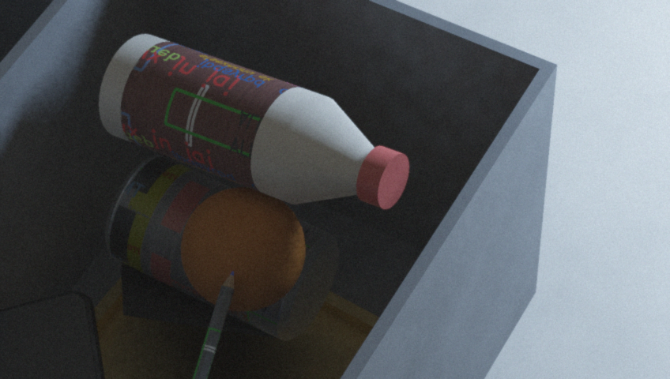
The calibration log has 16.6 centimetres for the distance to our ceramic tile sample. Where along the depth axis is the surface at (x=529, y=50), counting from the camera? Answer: Roughly 128 centimetres.
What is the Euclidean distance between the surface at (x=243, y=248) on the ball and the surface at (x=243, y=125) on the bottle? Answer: About 6.3 centimetres apart.
